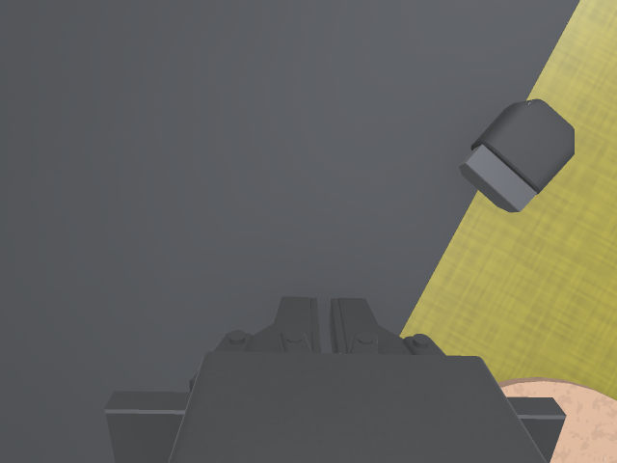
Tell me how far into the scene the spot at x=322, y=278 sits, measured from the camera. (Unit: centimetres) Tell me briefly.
It's 14.1 centimeters away.
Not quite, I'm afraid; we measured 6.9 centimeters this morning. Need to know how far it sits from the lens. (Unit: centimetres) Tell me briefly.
That's 6.9 centimeters.
